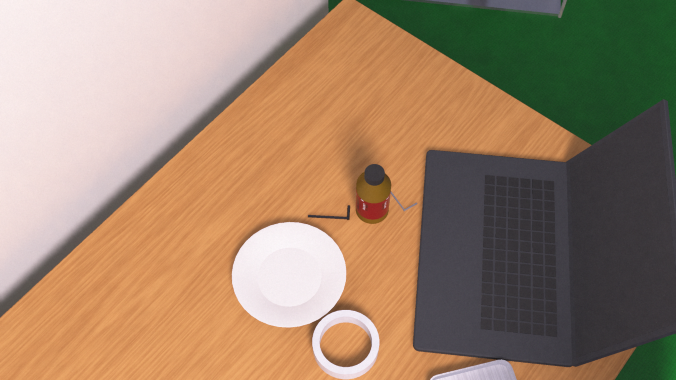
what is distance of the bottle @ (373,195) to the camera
around 123.3 centimetres
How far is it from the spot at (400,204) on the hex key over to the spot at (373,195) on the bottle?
around 10.1 centimetres
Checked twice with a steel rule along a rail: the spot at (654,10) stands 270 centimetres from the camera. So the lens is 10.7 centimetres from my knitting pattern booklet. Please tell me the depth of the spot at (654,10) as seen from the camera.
270 centimetres
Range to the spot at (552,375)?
around 120.6 centimetres
